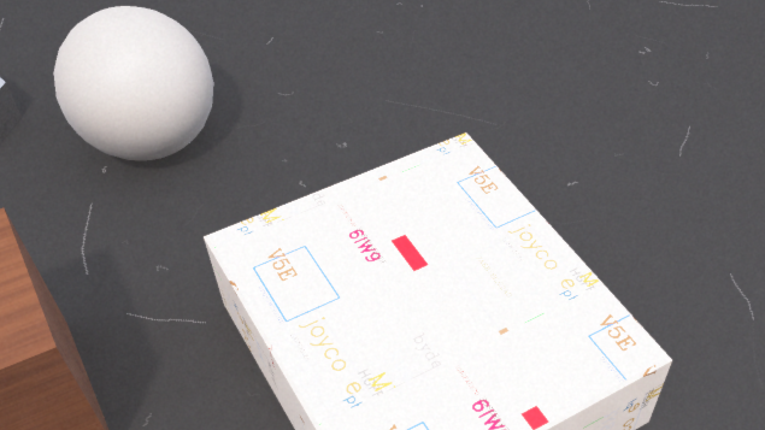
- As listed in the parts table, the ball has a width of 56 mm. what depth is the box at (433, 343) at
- Depth: 264 mm.
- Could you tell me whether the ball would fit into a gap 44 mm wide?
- no
